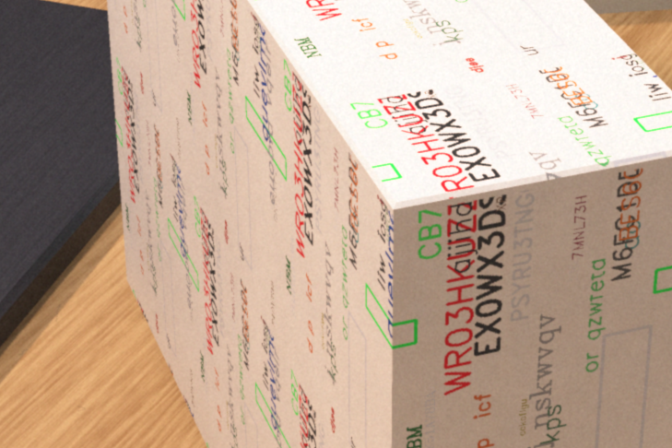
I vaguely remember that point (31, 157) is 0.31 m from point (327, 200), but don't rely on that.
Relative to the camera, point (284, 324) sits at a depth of 0.448 m.
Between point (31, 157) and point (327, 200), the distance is 0.256 m.
